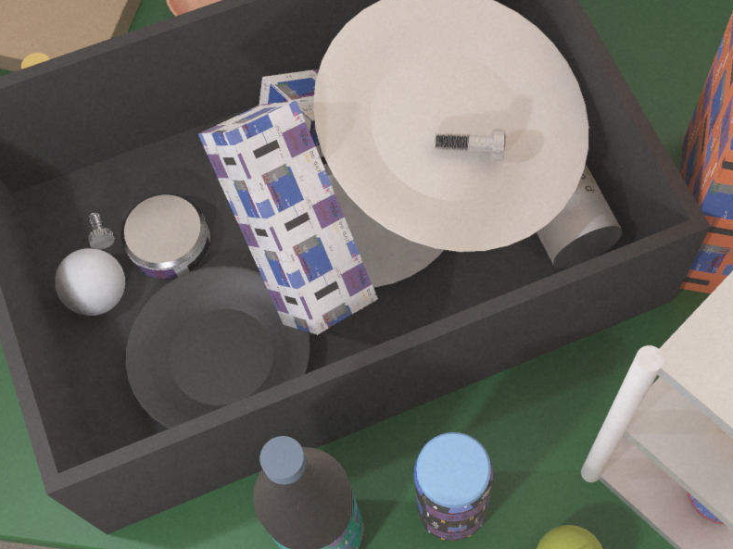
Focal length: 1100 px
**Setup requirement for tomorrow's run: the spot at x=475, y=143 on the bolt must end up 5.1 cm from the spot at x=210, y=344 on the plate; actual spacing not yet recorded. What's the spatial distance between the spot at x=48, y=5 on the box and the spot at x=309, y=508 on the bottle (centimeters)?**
72 centimetres

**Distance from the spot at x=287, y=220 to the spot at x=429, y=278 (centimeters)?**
20.6 centimetres

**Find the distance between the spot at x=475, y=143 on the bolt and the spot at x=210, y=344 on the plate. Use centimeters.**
33.2 centimetres

